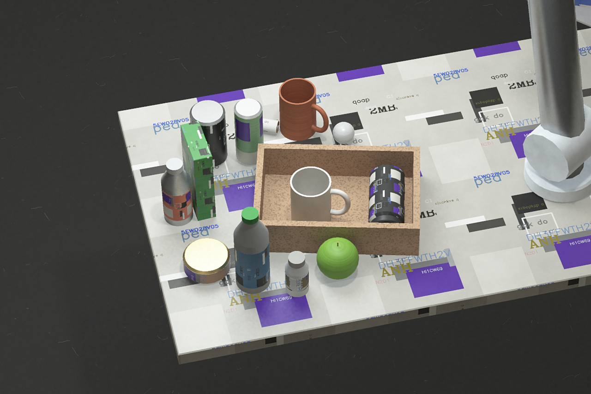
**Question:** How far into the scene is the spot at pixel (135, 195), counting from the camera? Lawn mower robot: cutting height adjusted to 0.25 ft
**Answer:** 15.7 ft

